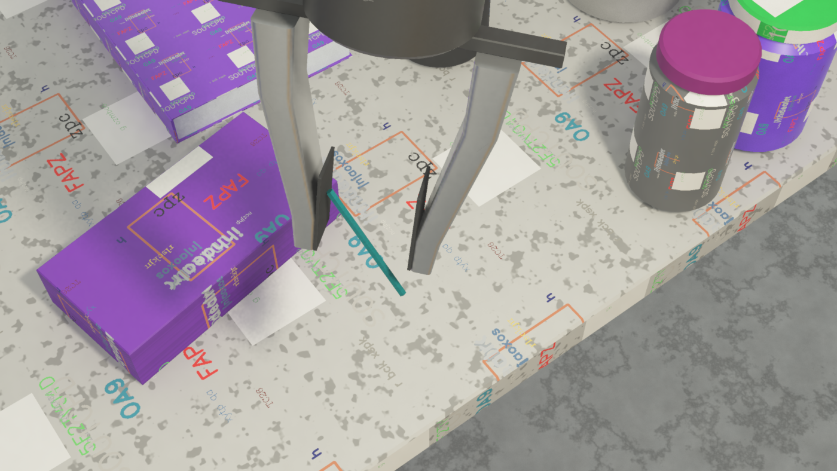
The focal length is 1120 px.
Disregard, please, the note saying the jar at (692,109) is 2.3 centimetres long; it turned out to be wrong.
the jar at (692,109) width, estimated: 6.4 centimetres
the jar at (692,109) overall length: 13.8 centimetres
